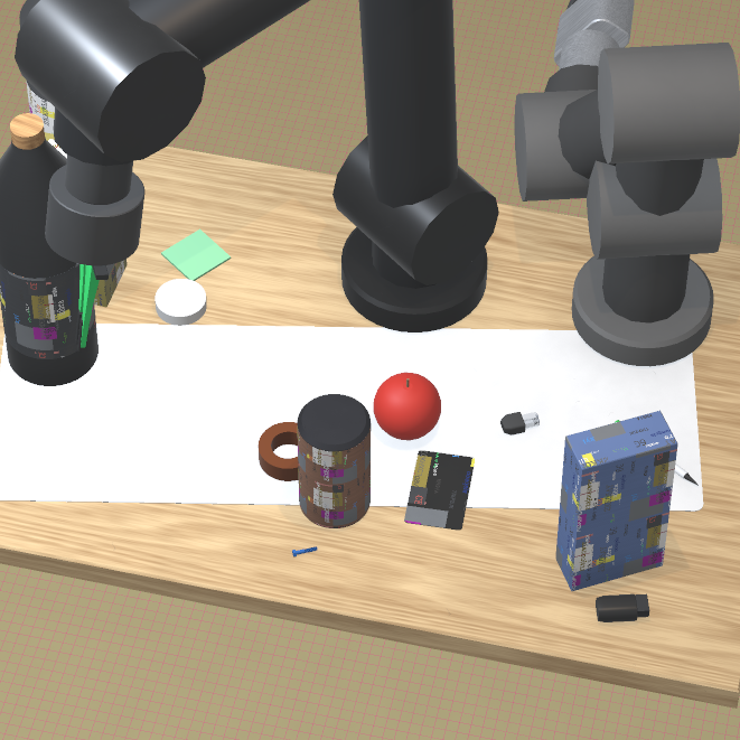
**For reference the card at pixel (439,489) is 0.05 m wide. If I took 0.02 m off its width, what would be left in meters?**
0.03 m

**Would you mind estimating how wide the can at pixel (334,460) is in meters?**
0.06 m

